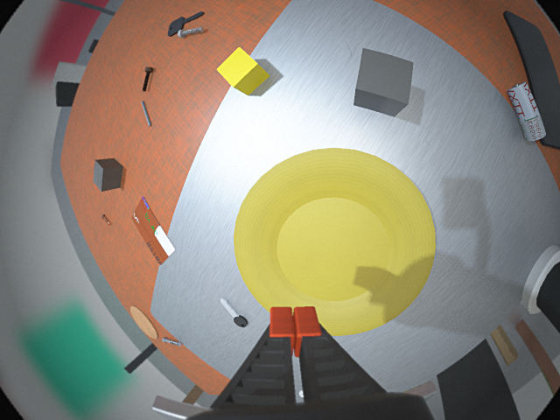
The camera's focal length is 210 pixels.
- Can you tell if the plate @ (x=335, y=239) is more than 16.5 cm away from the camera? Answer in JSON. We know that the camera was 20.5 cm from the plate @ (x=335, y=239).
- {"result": true}
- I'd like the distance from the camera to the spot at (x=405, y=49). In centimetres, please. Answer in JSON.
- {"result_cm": 13.8}
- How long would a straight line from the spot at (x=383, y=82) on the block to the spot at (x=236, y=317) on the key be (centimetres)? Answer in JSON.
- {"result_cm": 33.4}
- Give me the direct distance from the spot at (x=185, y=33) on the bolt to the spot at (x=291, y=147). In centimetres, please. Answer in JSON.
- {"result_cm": 23.8}
